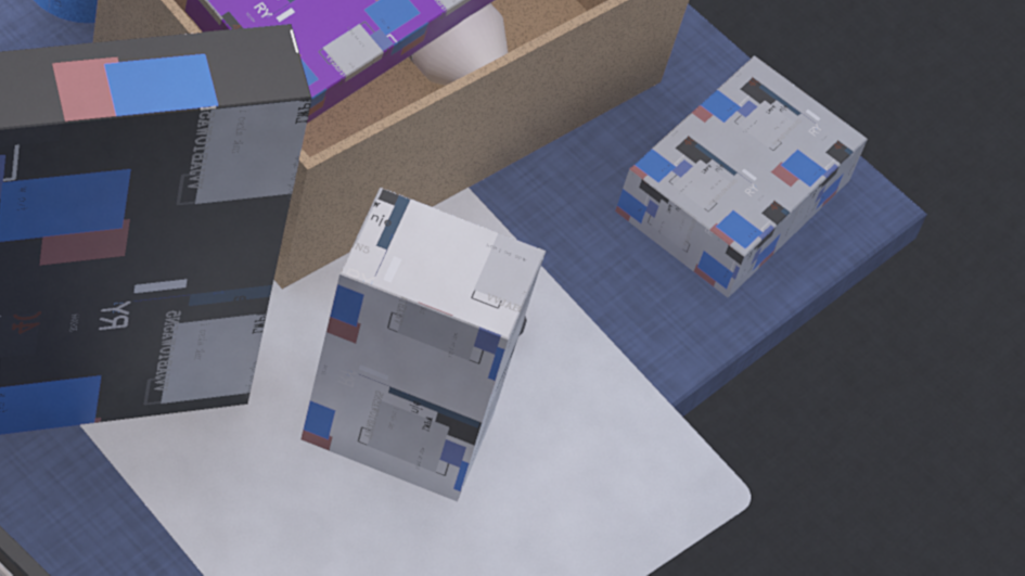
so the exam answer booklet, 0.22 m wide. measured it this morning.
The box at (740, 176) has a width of 0.1 m.
